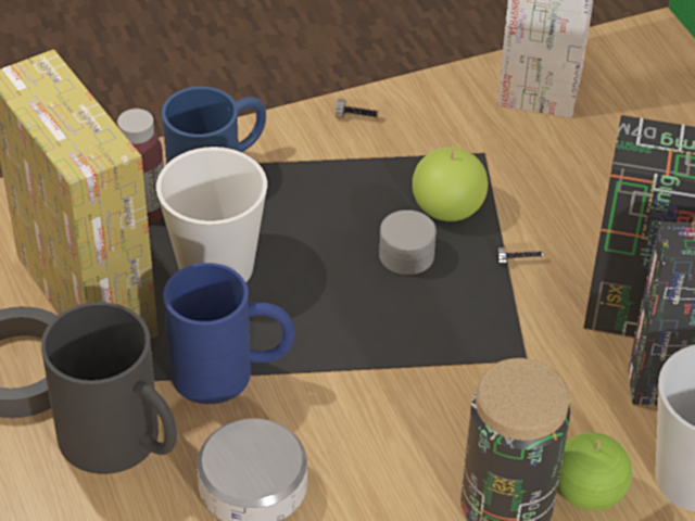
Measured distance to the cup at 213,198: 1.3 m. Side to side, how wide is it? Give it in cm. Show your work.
Distance from the camera ≈ 130.0 cm (given)
Edge pixels: (159, 202), (260, 219)
Apparent size = sqrt((260 - 159)^2 + (219 - 202)^2) = 102 px
Focal length ≈ 1720 px
Real size = distance from the camera * apparent size / focal length = 130.0 * 102 / 1720 = 7.7 cm
